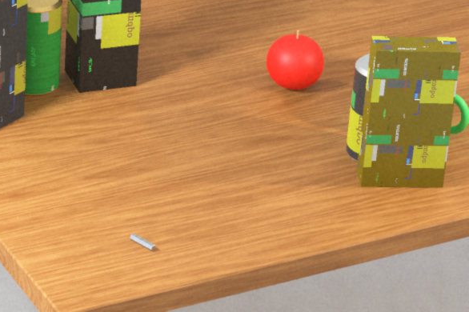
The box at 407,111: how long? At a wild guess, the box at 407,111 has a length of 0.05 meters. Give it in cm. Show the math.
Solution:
Distance ≈ 251.6 cm
Opposite edges: (400, 187), (417, 36)
Apparent size = √((417 - 400)² + (187 - 36)²) = 152 px
Focal length ≈ 2190 px
Real size = distance × apparent size / focal length = 251.6 × 152 / 2190 = 17.5 cm
